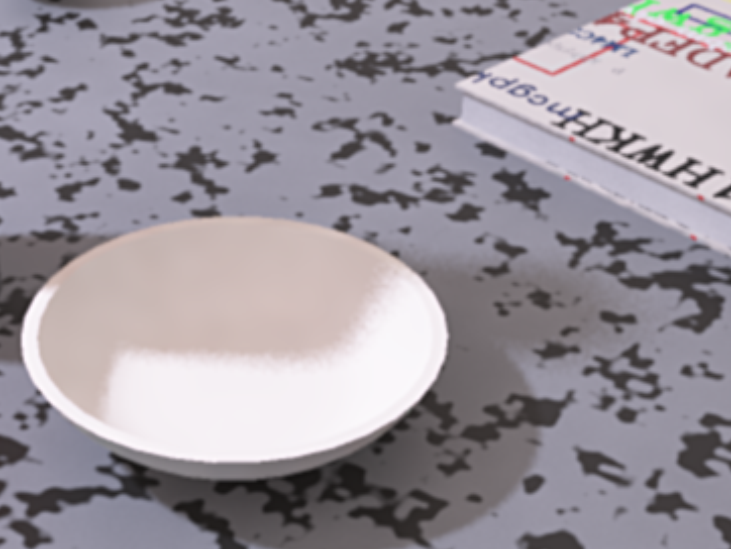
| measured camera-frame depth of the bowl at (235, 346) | 0.36 m |
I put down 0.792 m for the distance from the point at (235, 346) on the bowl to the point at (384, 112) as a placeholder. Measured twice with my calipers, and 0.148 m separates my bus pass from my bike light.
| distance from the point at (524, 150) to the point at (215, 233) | 0.109 m |
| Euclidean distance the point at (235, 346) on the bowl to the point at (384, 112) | 0.125 m |
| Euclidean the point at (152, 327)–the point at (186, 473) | 0.061 m |
